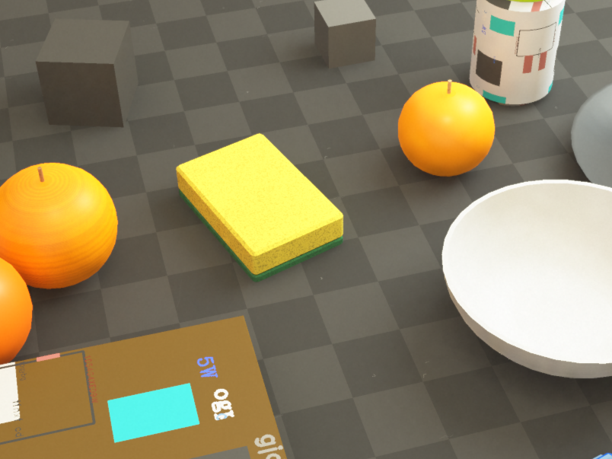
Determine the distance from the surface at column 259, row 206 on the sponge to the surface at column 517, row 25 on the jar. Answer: about 234 millimeters
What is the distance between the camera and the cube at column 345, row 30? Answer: about 886 millimeters
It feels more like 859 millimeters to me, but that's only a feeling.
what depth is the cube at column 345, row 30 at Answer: about 886 millimeters
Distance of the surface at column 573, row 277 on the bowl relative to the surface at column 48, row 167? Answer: about 339 millimeters
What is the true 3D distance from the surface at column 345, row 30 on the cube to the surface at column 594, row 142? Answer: about 215 millimeters
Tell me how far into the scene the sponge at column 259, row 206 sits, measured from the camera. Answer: about 744 millimeters
